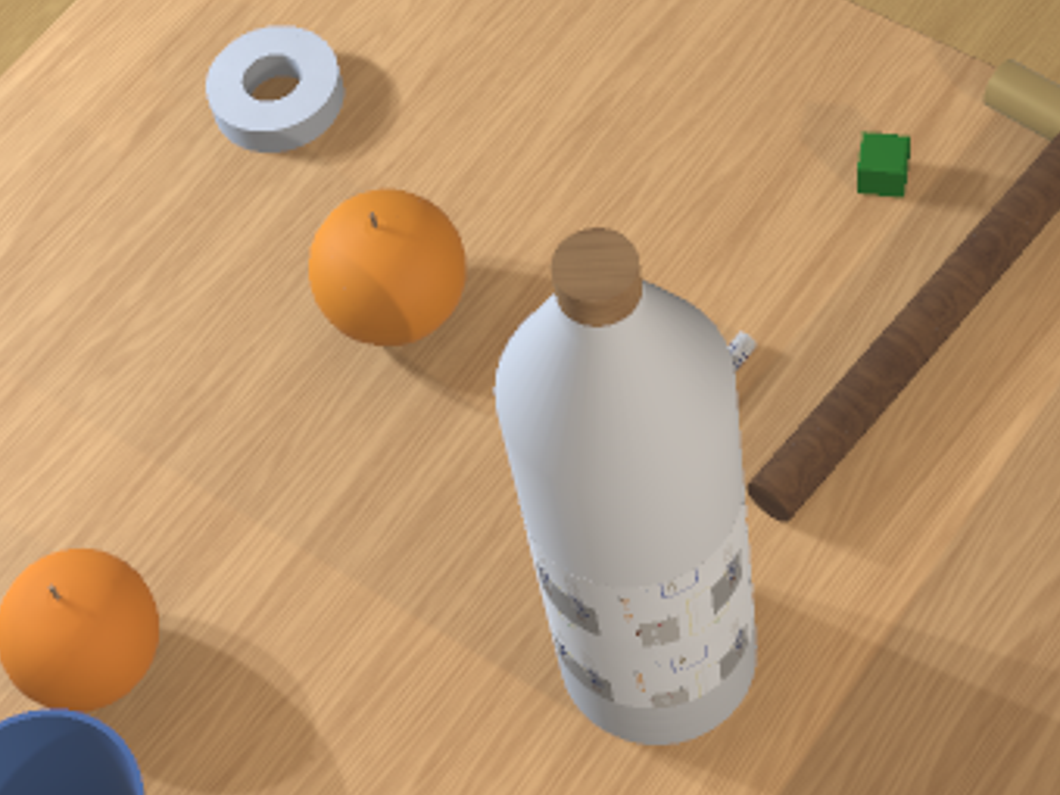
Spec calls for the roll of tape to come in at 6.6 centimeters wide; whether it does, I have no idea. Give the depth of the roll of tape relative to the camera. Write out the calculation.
Actual size ~ 7.1 cm
Opposite edges: (212, 110), (339, 67)
Apparent size = sqrt((339 - 212)**2 + (110 - 67)**2) = 134 px
Focal length ~ 2290 px
Distance = focal length * actual size / apparent size = 2290 * 7.1 / 134 = 121.3 cm
